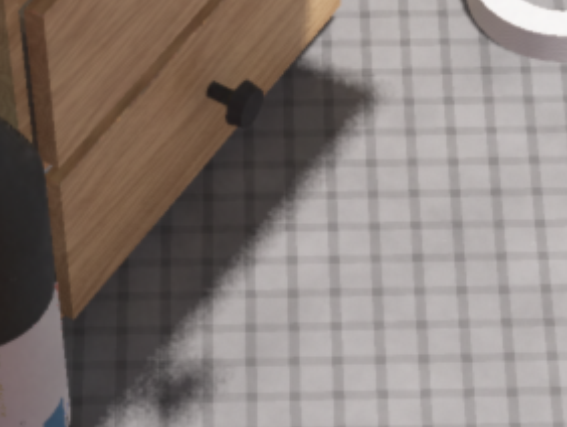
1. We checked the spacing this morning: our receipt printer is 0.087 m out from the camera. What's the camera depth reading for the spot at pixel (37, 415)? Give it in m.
about 1.5 m
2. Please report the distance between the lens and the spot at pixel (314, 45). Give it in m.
about 1.8 m
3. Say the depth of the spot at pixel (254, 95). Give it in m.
about 1.7 m
